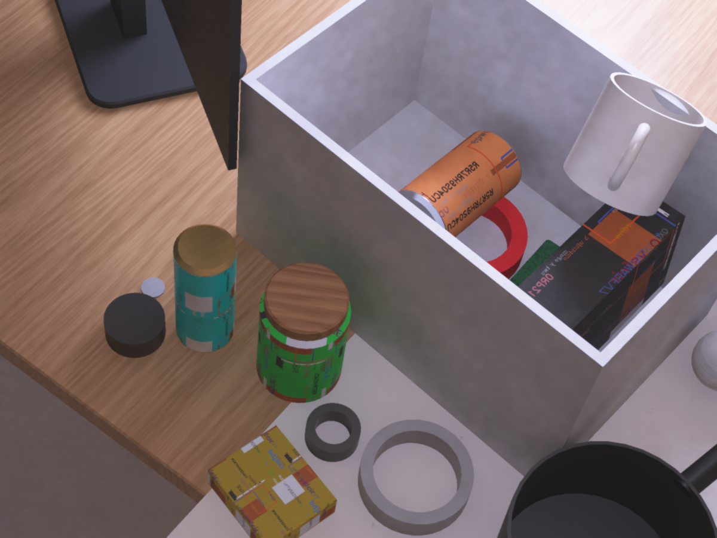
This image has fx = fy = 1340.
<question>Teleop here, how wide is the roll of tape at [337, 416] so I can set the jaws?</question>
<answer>4.8 centimetres</answer>
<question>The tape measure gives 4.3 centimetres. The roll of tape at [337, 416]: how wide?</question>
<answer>4.3 centimetres</answer>
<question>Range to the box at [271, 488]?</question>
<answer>99.8 centimetres</answer>
